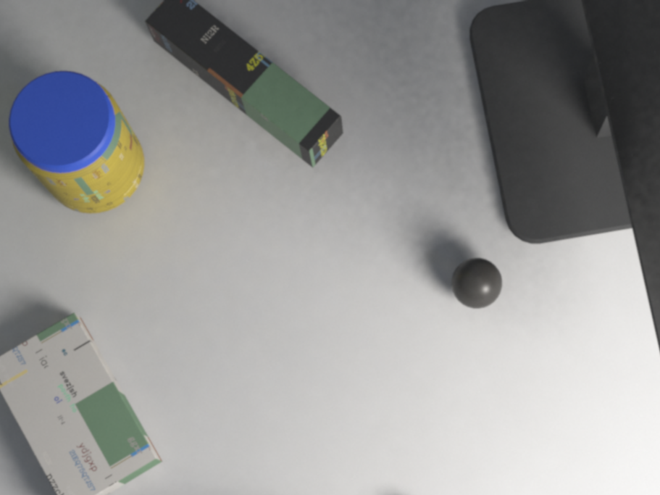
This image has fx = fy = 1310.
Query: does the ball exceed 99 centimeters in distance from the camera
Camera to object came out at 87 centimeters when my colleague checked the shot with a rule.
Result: No
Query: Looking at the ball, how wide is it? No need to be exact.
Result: Roughly 3 centimeters
